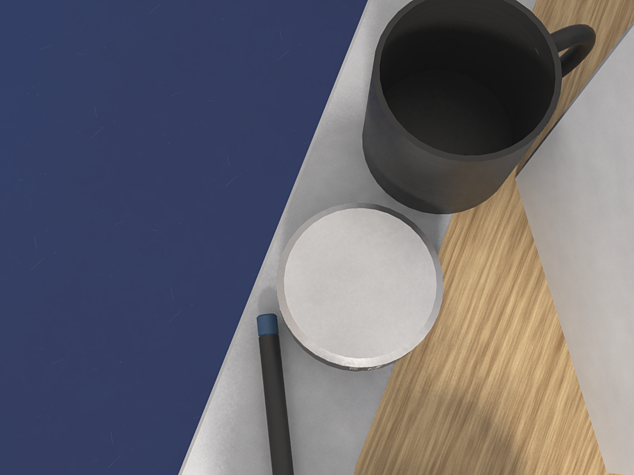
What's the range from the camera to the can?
I'd estimate 44.1cm.
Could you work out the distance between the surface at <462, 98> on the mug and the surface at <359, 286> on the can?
It comes to 13.2cm.
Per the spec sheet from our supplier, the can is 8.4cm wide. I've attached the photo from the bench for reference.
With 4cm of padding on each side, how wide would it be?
It works out to 16.4cm.
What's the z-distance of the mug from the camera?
It's 49.6cm away.
